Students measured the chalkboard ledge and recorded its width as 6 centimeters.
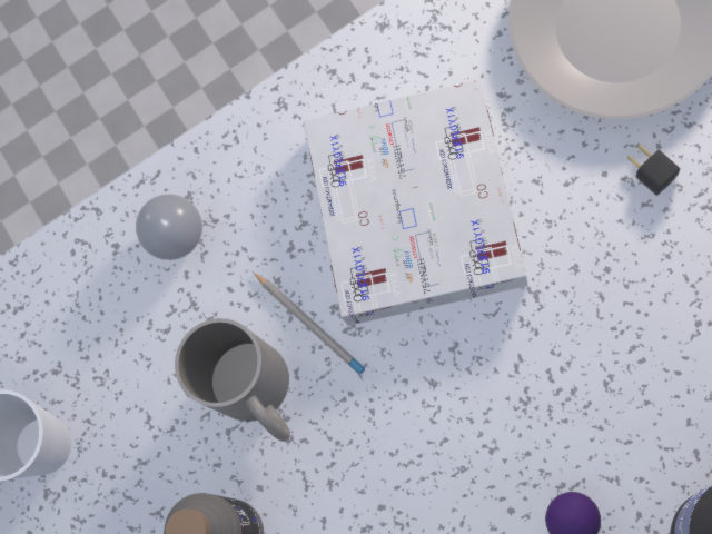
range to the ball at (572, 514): 95 centimeters
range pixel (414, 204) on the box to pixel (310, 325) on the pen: 13 centimeters
